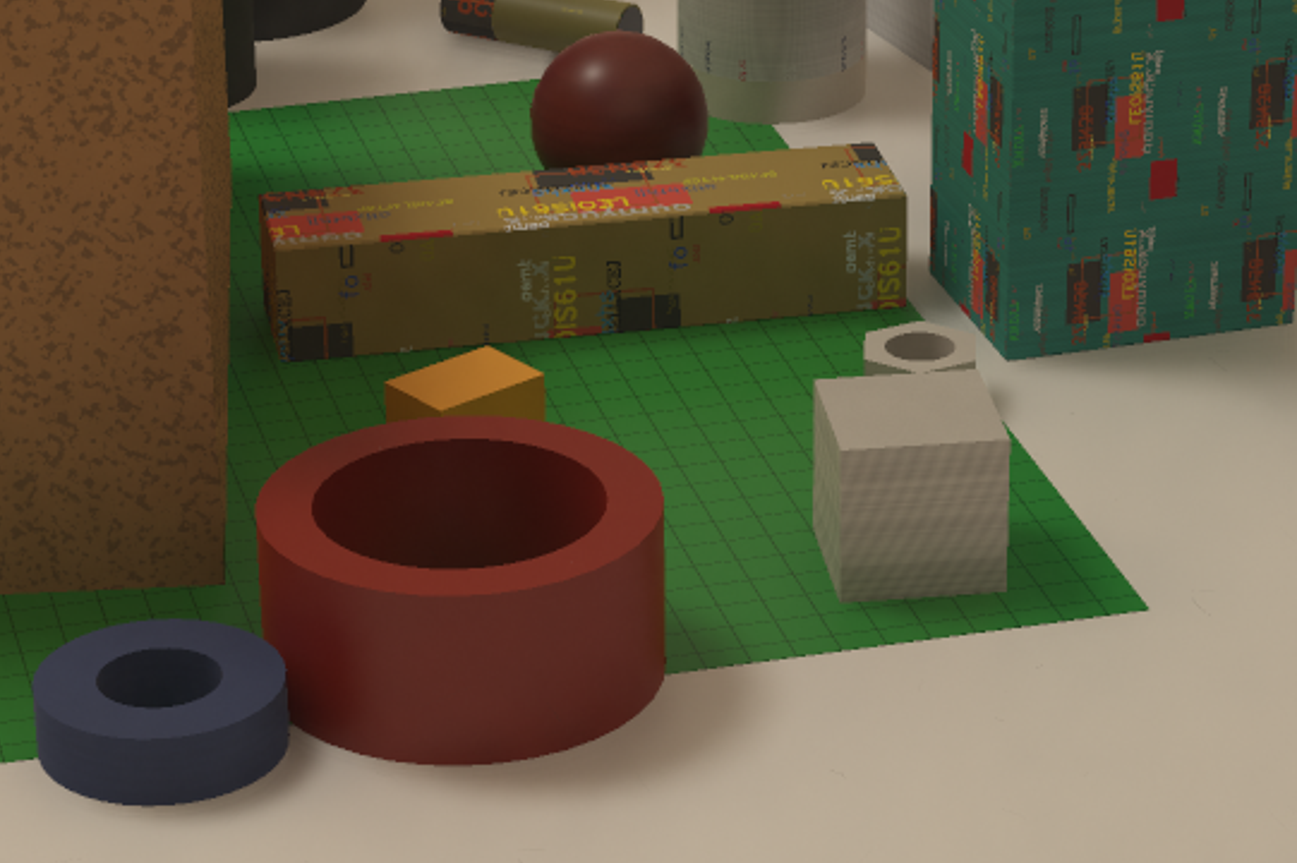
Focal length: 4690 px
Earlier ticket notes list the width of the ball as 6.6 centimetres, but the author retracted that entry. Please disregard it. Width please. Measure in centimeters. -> My estimate is 5.3 centimetres.
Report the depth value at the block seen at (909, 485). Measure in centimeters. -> Depth: 123.6 centimetres.
